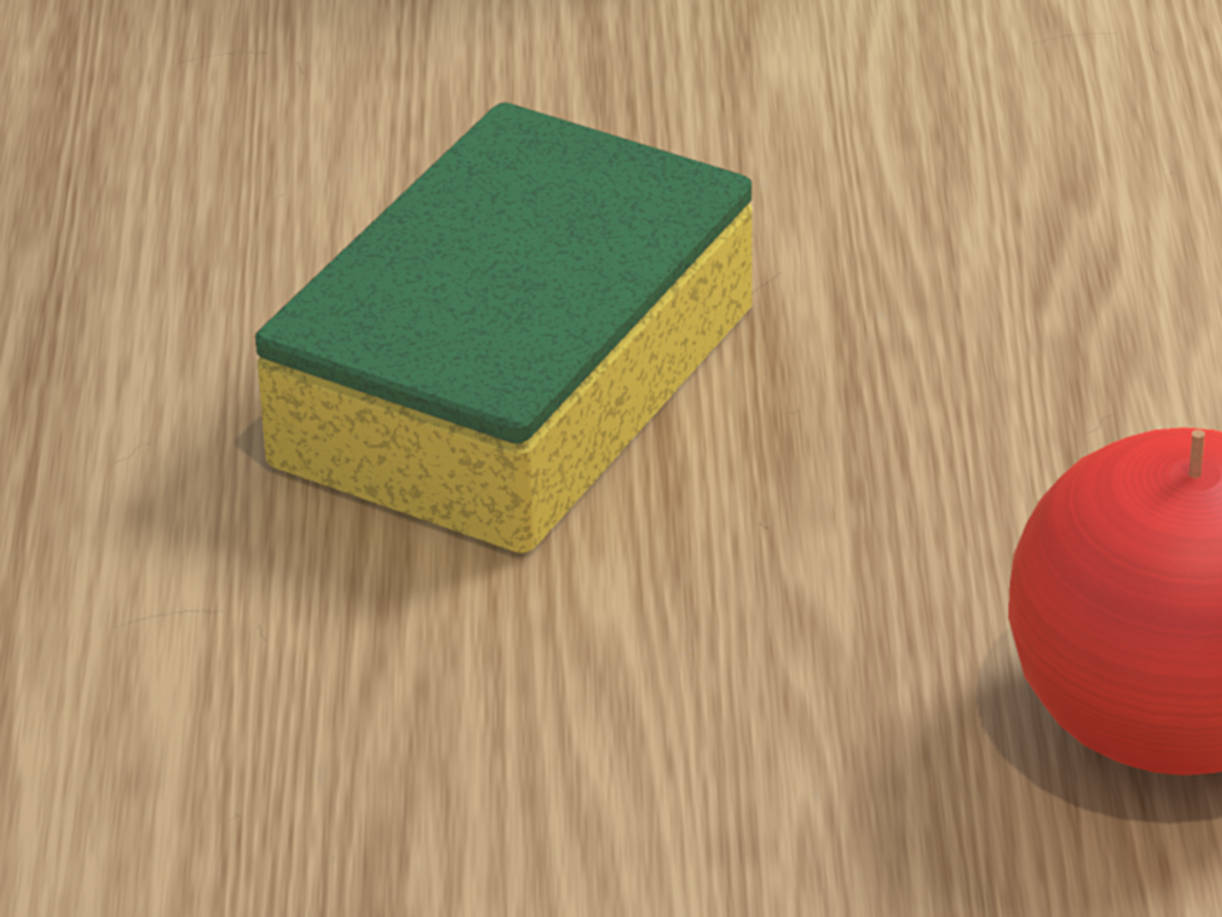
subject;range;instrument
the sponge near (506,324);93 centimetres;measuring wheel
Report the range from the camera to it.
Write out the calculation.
Distance from the camera = 93.0 cm, as given
There's nothing to calculate: the depth is 93.0 cm.
